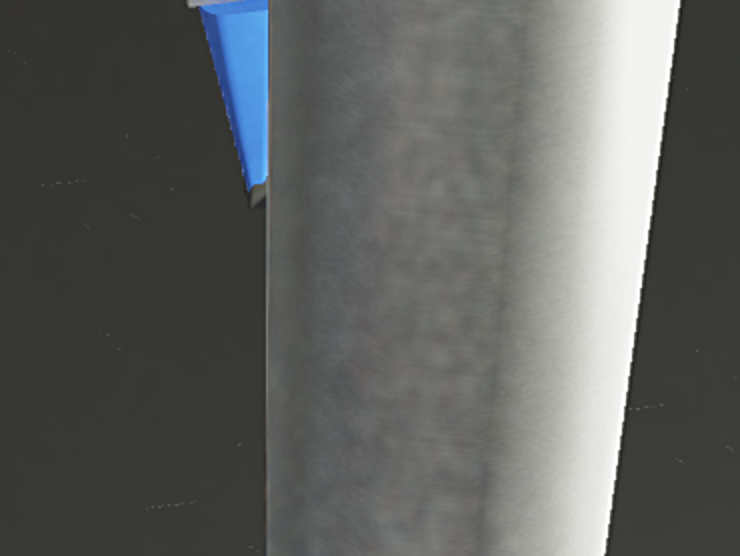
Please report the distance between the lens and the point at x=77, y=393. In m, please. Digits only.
2.054
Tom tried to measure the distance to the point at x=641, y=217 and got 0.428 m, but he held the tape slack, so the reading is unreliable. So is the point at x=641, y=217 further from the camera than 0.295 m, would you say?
yes
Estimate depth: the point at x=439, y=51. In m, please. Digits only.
0.382
